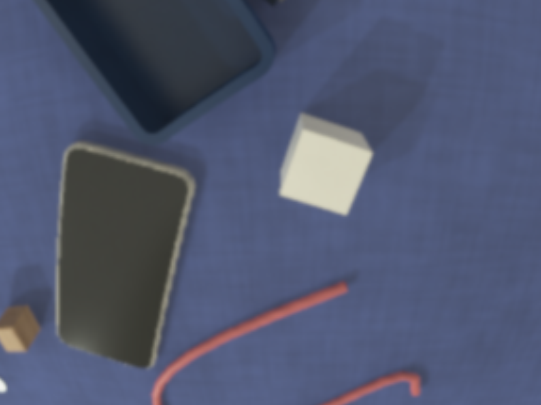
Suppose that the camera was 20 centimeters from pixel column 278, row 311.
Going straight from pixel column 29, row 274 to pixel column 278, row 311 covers 13 centimeters.
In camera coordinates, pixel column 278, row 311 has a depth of 20 centimeters.
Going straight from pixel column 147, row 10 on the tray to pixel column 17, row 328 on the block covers 17 centimeters.
